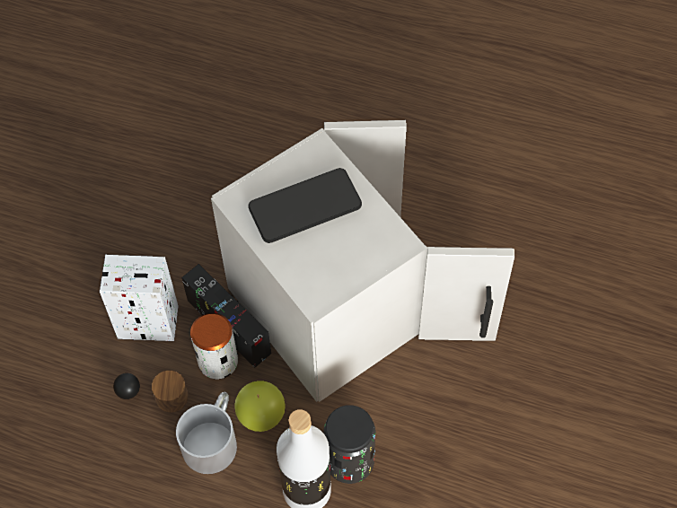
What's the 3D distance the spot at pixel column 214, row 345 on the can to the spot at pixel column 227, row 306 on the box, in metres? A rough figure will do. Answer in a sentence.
A straight line from the spot at pixel column 214, row 345 on the can to the spot at pixel column 227, row 306 on the box would be 0.1 m long.

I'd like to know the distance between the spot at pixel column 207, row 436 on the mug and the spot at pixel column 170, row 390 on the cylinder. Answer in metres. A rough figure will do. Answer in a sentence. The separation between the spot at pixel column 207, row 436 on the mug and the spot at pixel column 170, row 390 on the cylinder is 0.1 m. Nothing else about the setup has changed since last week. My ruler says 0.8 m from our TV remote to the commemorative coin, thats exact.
The vector from the spot at pixel column 207, row 436 on the mug to the spot at pixel column 170, row 390 on the cylinder has a length of 0.1 m.

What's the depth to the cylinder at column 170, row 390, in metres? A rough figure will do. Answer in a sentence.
The camera is separated from the cylinder at column 170, row 390 by 2.1 m.

